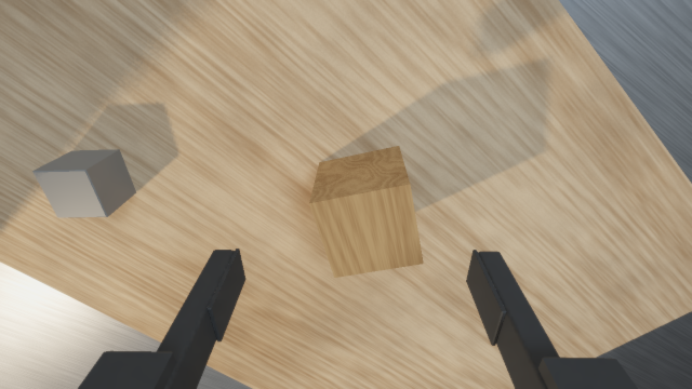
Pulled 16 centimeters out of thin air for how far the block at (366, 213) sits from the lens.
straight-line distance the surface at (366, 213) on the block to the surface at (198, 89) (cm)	11.6
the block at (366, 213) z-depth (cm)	16.6
